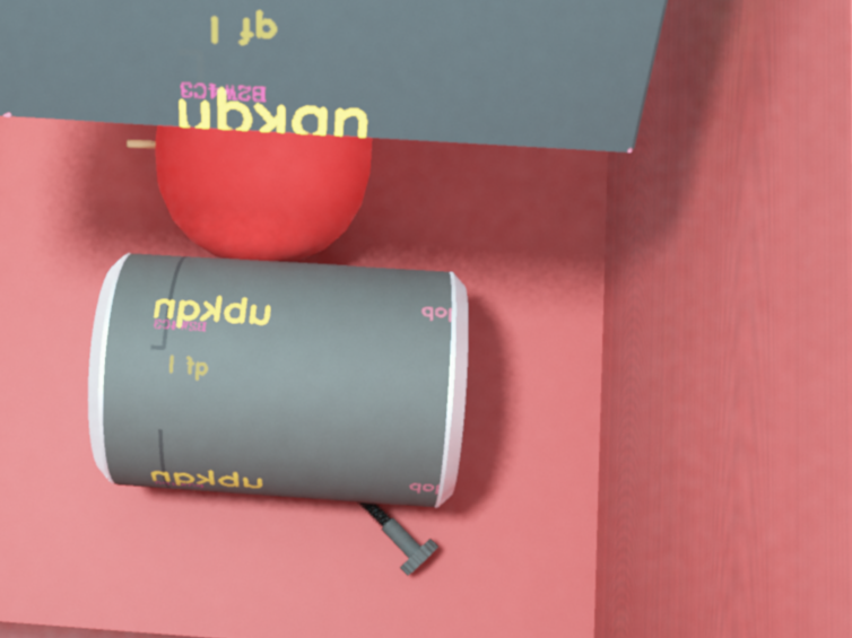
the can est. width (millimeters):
71
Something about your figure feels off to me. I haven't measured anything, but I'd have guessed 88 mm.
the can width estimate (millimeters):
71
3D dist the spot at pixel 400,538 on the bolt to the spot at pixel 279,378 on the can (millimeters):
85
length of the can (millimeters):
109
